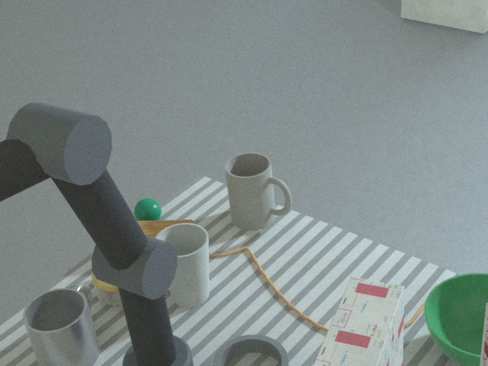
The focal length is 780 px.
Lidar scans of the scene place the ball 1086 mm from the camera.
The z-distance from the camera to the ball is 1086 mm.
